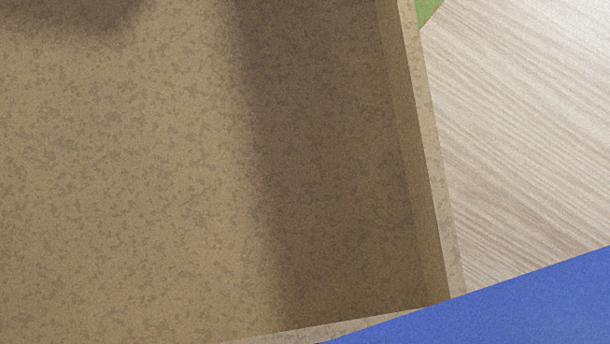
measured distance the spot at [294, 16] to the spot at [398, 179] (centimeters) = 10.1
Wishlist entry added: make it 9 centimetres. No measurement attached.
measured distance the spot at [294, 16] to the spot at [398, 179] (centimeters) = 10.1
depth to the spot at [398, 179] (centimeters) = 125.9
